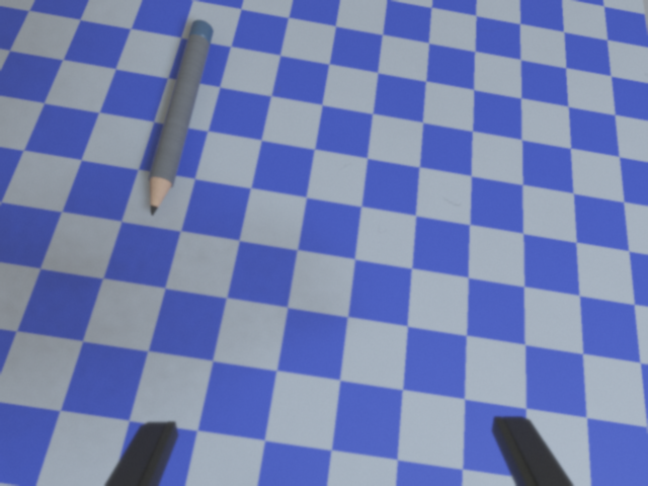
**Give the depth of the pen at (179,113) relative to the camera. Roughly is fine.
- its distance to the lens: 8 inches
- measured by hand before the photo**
8 inches

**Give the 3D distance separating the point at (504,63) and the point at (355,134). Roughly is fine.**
4 inches

